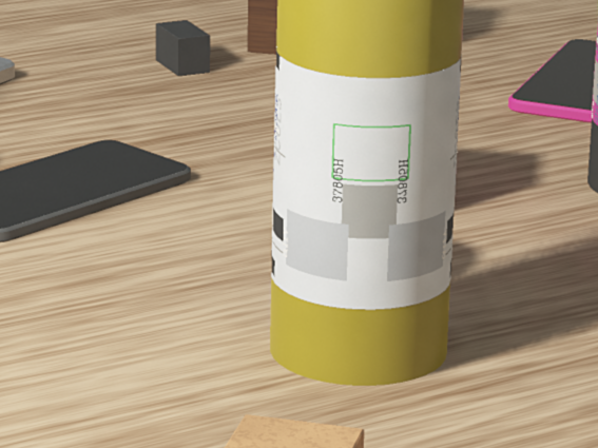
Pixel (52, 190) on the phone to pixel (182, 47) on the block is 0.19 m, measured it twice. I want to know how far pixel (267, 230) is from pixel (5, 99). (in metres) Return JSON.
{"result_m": 0.21}
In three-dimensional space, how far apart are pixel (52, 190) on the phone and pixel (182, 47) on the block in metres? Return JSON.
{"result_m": 0.19}
